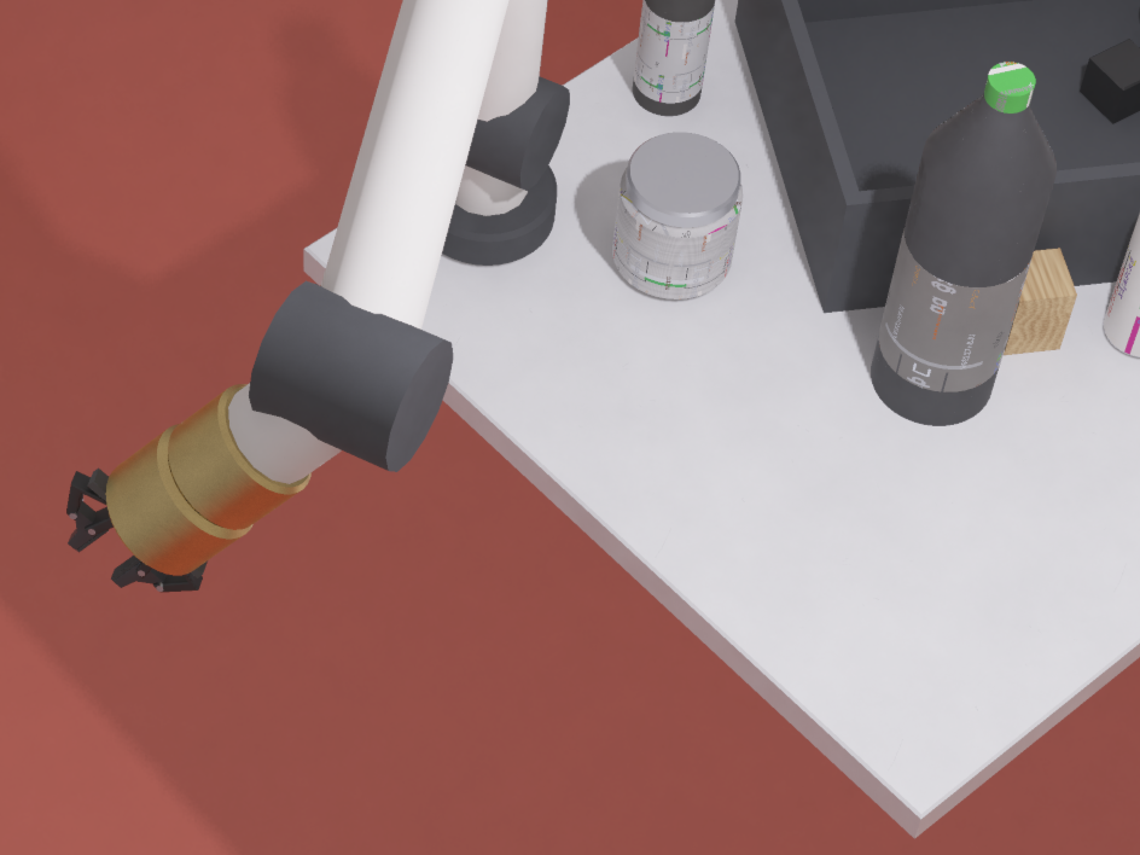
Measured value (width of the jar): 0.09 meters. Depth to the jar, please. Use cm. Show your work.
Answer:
Physical size = 9.0 cm (from the question)
Endpoints: (617, 208), (738, 223)
Size in pixels = √((738 - 617)² + (223 - 208)²) = 122 px
Focal length ≈ 3050 px
Depth = focal length × physical size / size in pixels = 3050 × 9.0 / 122 = 225.0 cm
